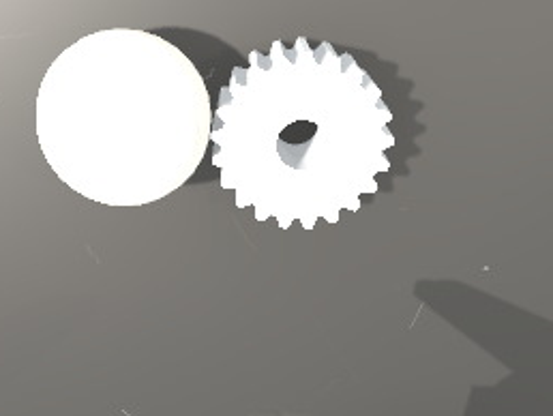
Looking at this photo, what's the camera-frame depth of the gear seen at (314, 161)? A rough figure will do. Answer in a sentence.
The distance between the lens and the gear seen at (314, 161) is 8 inches.

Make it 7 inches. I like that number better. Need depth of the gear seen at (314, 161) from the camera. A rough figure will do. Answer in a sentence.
The distance between the lens and the gear seen at (314, 161) is 8 inches.

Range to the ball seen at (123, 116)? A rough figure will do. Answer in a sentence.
Along the camera's viewing axis, the ball seen at (123, 116) is 7 inches out.

